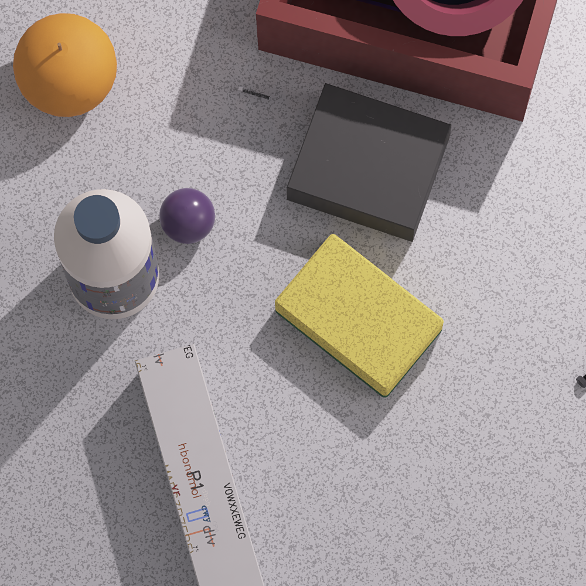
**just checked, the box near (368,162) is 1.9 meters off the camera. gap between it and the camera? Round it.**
1.9 meters

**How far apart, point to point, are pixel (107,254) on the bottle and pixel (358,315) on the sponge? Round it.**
~0.2 meters

